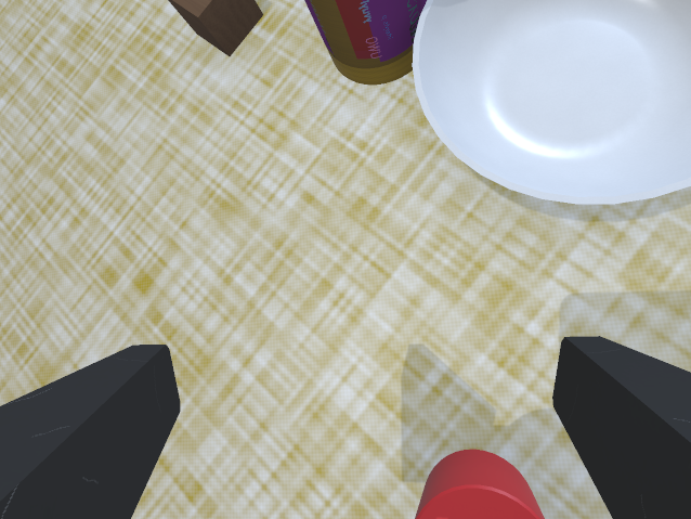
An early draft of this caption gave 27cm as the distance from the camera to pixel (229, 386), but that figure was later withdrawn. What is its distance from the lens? 22.9cm
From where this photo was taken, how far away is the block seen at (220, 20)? 25.3cm
